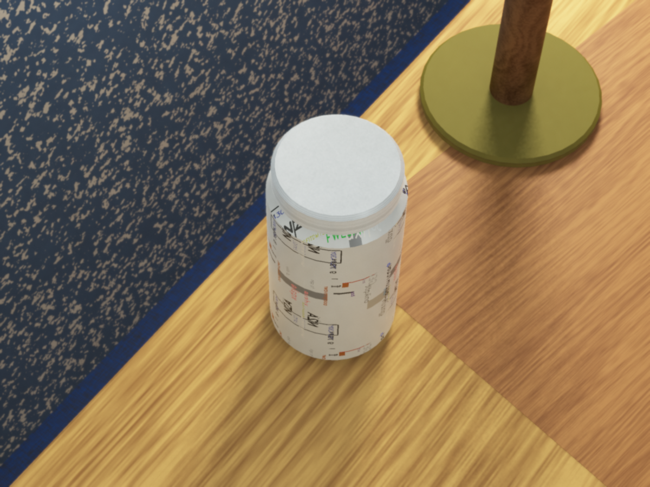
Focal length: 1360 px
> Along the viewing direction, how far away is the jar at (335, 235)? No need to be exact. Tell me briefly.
Roughly 0.63 metres from the viewpoint.
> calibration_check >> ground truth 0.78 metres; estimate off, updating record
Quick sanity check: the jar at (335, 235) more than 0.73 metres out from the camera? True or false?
True.
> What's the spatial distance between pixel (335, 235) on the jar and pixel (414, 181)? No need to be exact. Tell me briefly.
It comes to 0.22 metres.
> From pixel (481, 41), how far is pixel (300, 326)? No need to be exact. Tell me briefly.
Straight line: 0.31 metres.
